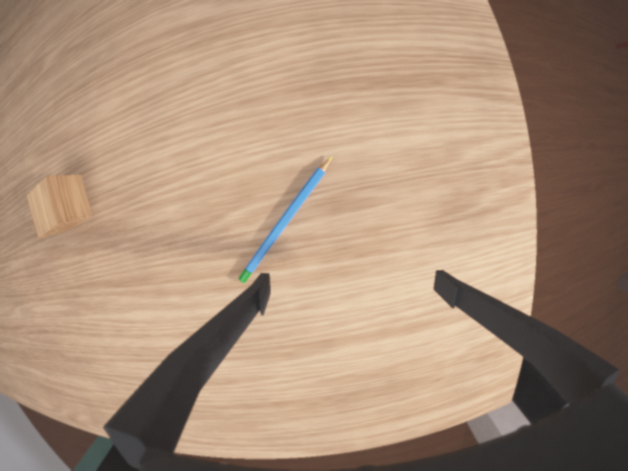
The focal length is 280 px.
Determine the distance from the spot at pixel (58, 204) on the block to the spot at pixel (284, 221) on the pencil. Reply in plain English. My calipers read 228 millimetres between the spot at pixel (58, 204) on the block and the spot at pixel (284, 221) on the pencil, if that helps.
The spot at pixel (58, 204) on the block and the spot at pixel (284, 221) on the pencil are 228 millimetres apart.
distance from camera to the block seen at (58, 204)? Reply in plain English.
The block seen at (58, 204) is at a depth of 184 millimetres.
